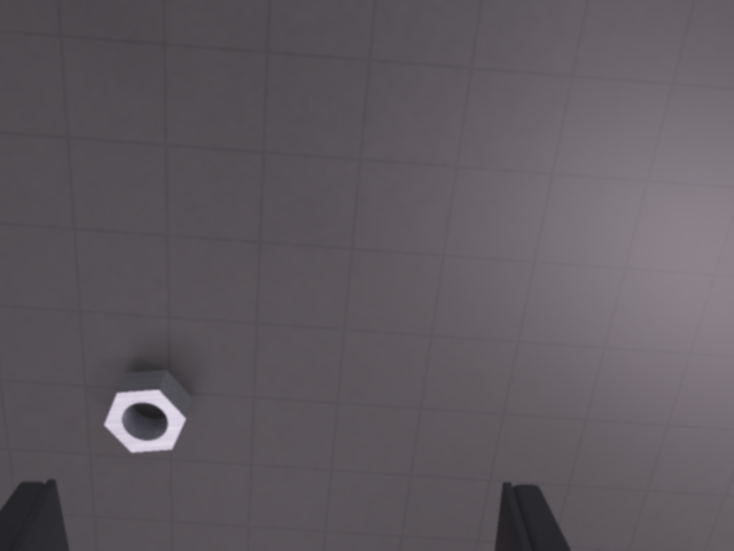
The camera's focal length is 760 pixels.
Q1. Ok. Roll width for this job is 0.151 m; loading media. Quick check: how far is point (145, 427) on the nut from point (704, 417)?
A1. 0.21 m

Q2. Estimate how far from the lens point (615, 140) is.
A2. 0.247 m

